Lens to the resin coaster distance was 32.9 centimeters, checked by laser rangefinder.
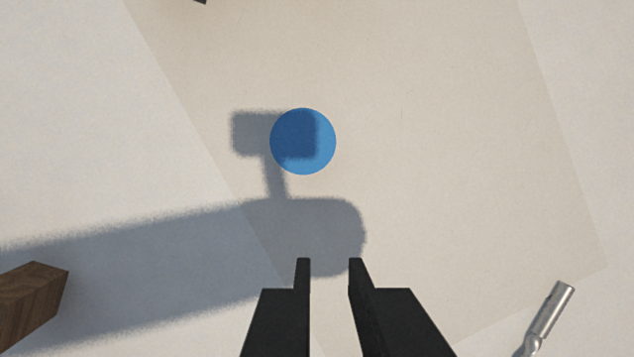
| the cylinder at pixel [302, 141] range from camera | 17.6 centimeters |
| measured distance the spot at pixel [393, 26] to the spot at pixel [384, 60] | 2.6 centimeters |
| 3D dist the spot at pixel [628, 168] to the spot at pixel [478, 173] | 13.6 centimeters |
